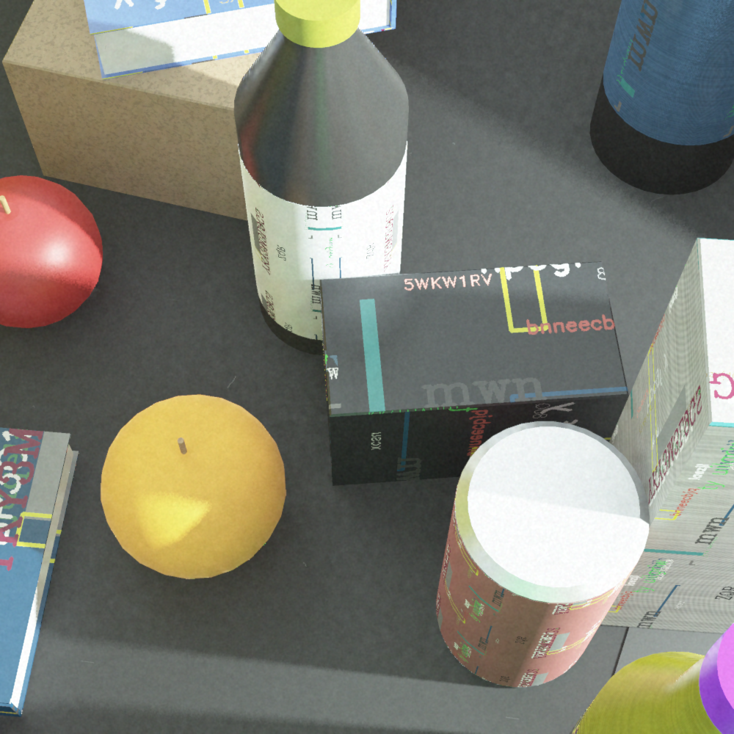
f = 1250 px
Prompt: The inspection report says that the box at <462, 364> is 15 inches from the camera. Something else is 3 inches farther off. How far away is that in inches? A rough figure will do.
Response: That would be 18 inches.

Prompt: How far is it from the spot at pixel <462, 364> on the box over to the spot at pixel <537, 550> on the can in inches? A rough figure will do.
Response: The straight-line distance between the spot at pixel <462, 364> on the box and the spot at pixel <537, 550> on the can is 3 inches.

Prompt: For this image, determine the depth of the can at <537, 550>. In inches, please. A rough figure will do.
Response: The z-distance from the camera to the can at <537, 550> is 12 inches.

